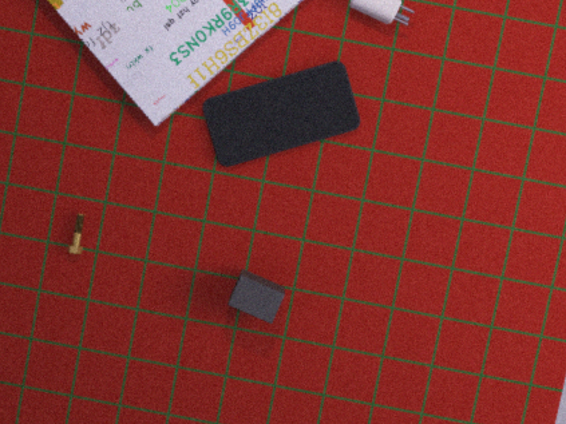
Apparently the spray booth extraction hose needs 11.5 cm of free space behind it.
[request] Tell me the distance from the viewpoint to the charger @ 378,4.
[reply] 81.7 cm
